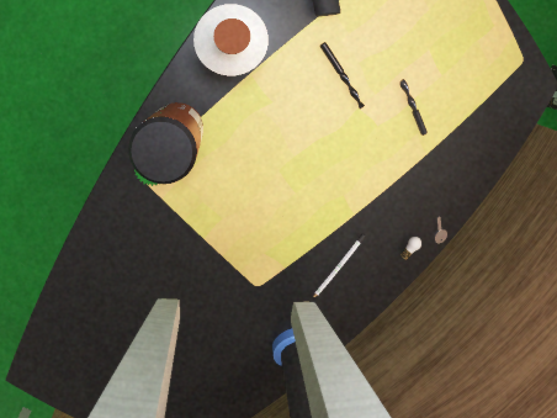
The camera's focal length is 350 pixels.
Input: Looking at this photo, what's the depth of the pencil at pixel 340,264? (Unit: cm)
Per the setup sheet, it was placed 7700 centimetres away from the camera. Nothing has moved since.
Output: I think there's been a mix-up: it looks like 52.9 centimetres, not 7700 centimetres.
